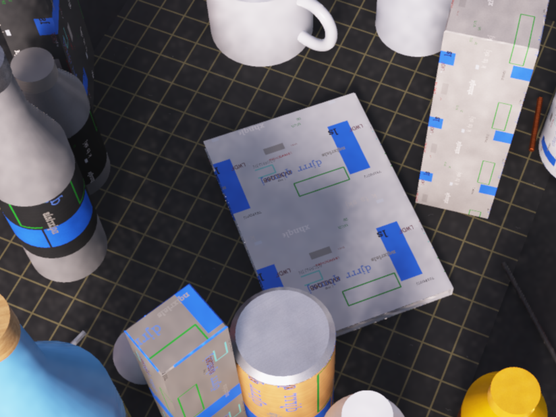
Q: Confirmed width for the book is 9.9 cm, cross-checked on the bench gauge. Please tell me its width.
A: 9.9 cm
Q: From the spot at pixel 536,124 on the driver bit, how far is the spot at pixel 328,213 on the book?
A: approximately 14.4 cm
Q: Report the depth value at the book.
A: approximately 57.6 cm
